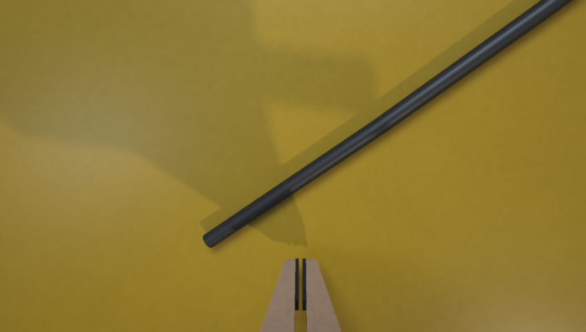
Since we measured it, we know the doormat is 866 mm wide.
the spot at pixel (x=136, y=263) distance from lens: 149 mm.
